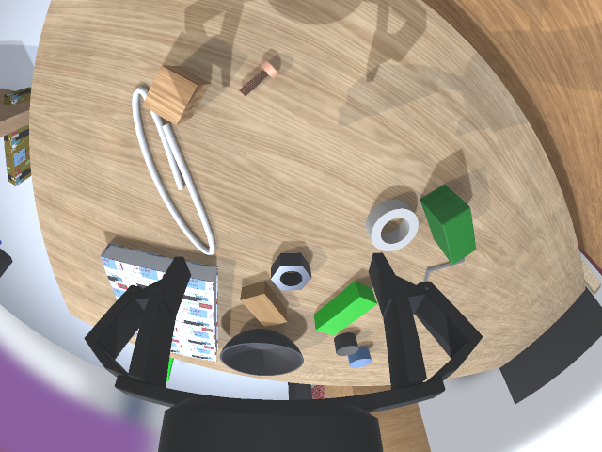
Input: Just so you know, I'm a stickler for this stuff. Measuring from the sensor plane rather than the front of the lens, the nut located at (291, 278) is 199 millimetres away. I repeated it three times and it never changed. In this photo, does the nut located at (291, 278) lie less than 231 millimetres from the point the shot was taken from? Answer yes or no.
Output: yes
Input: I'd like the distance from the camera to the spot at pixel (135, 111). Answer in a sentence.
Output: The camera is 115 millimetres from the spot at pixel (135, 111).
